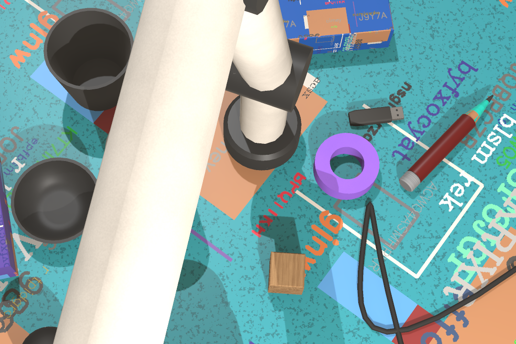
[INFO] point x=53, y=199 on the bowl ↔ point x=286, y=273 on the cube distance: 0.23m.
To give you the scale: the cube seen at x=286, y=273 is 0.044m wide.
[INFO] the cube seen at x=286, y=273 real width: 0.044m.
